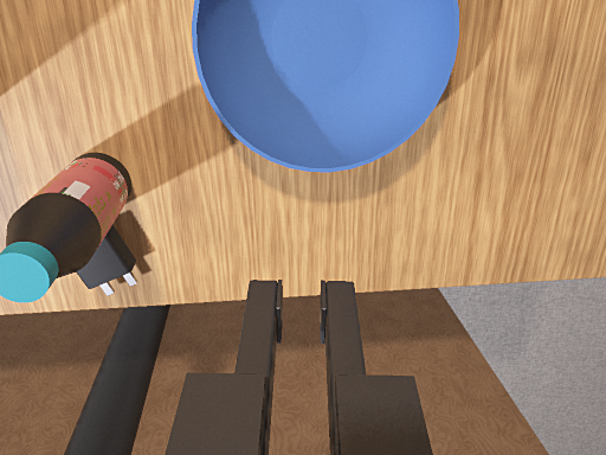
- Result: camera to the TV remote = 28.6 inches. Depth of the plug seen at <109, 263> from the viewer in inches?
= 15.2
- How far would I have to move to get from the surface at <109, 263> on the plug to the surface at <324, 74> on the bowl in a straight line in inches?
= 9
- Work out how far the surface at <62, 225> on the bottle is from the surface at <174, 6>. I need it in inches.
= 6.8
